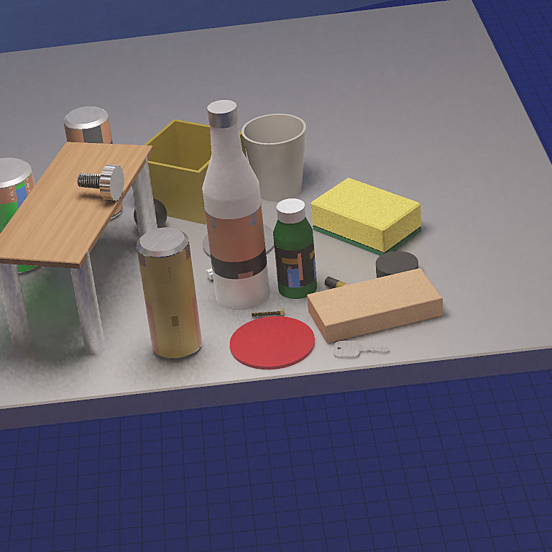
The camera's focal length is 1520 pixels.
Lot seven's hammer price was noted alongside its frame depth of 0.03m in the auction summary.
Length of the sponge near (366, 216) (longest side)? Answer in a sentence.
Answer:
Along its longest axis, the sponge near (366, 216) measures 0.12m.
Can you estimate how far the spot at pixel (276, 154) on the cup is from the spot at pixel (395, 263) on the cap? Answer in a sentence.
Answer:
Between the spot at pixel (395, 263) on the cap and the spot at pixel (276, 154) on the cup, the distance is 0.22m.
